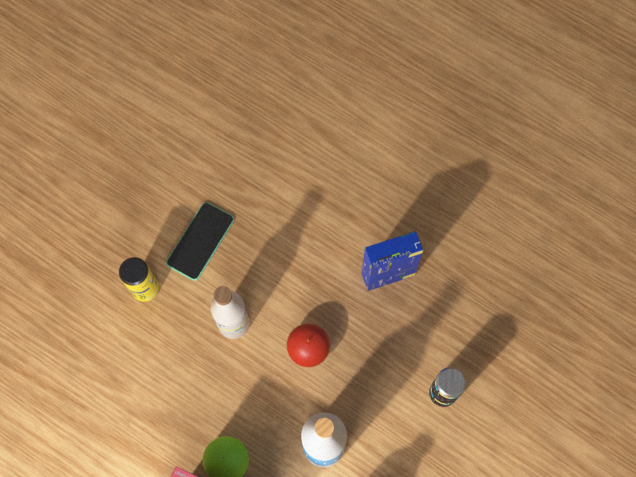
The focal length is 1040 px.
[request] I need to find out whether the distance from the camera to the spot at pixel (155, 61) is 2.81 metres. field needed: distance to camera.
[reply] 2.13 metres
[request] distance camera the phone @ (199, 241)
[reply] 2.01 metres
